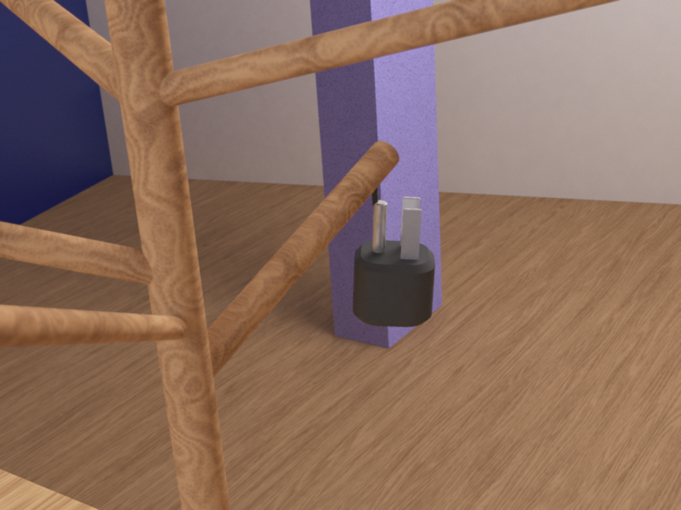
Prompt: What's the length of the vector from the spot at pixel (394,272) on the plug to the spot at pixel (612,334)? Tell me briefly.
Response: Roughly 2.318 meters.

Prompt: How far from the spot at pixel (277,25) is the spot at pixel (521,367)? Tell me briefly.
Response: About 1.875 meters.

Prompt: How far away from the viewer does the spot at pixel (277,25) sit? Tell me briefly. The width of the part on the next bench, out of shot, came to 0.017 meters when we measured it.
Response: Looks like 3.714 meters.

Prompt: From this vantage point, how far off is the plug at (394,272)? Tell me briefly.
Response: That's 0.338 meters.

